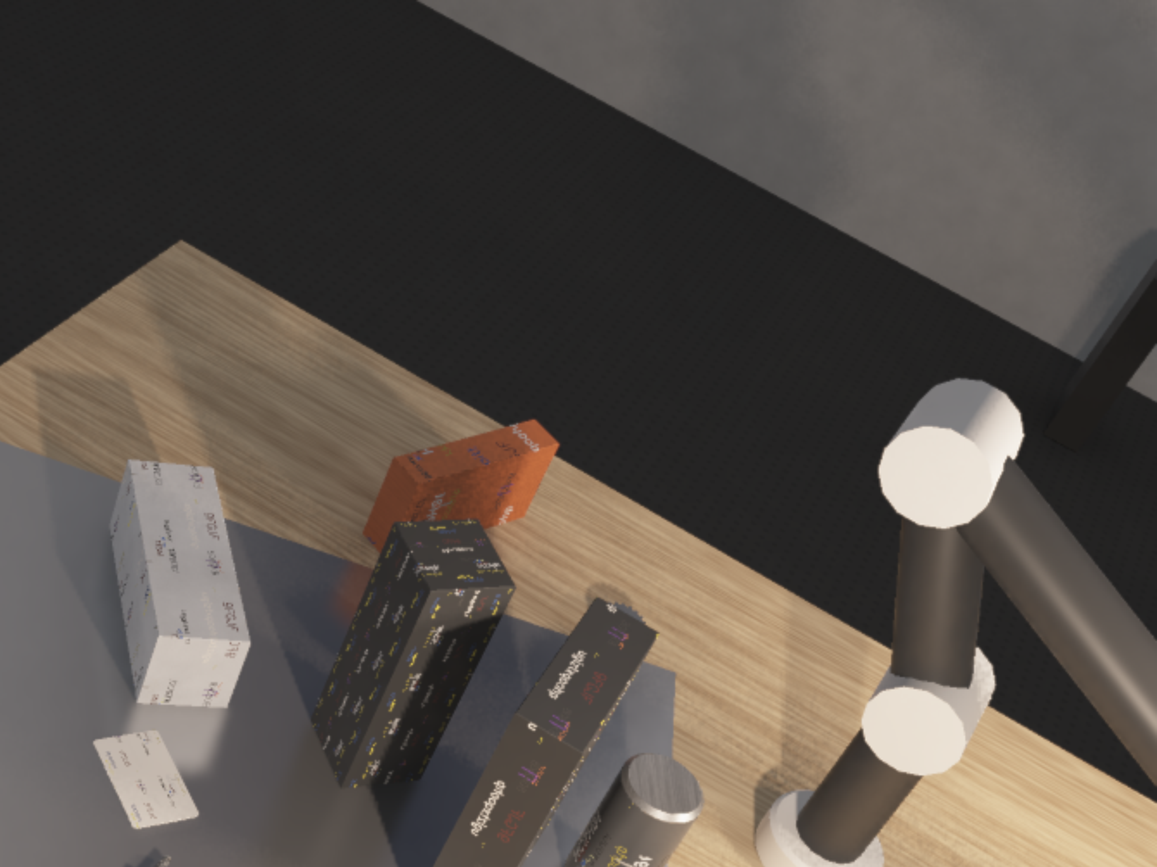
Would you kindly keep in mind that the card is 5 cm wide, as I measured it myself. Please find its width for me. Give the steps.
Real size ≈ 5.0 cm (as stated)
Answer: 5.0 cm
